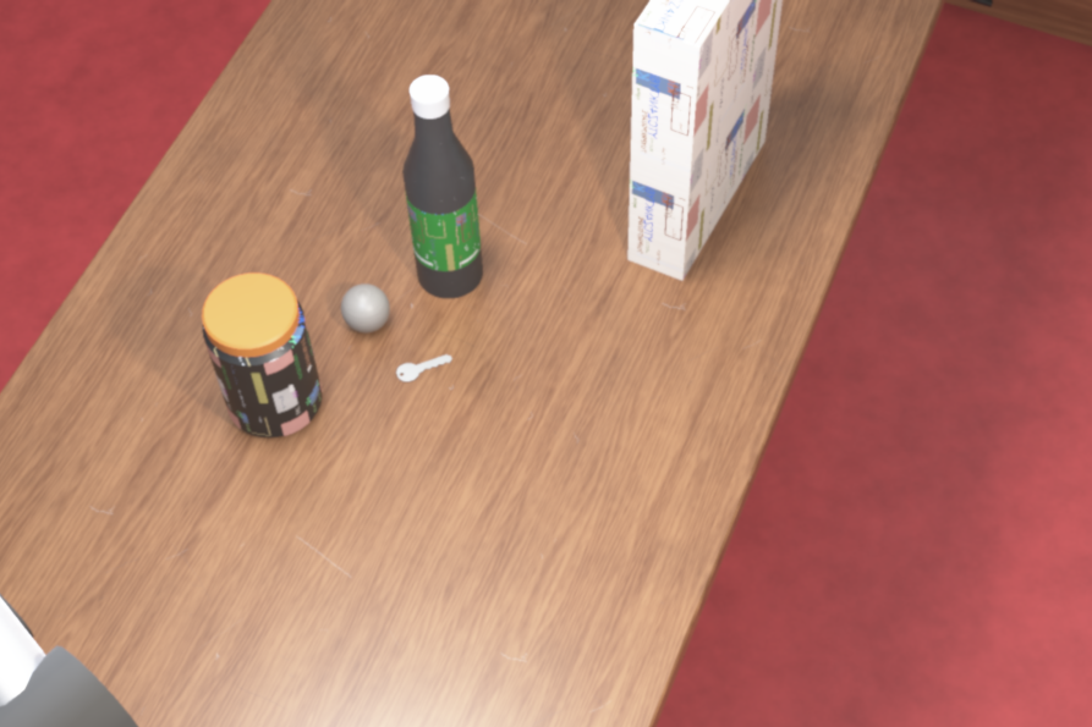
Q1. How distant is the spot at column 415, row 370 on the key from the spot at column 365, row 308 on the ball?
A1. 0.07 meters.

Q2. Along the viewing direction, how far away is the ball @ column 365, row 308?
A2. 1.47 meters.

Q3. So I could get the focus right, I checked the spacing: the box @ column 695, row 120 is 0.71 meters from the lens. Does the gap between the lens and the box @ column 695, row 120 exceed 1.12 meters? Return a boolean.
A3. False

